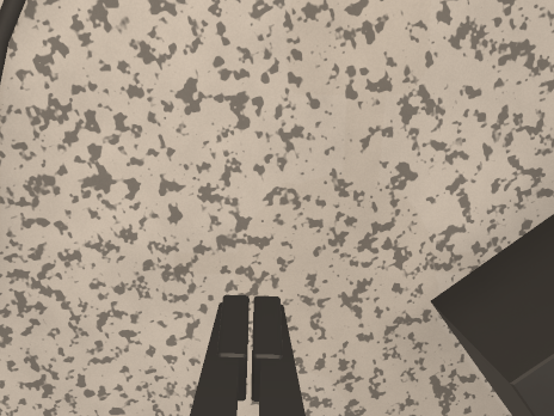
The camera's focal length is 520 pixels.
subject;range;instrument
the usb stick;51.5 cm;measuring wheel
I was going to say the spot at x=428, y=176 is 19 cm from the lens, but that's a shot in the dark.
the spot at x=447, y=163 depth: 23.9 cm
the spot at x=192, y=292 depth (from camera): 23.9 cm
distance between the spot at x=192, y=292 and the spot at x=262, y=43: 11.4 cm
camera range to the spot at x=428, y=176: 24 cm
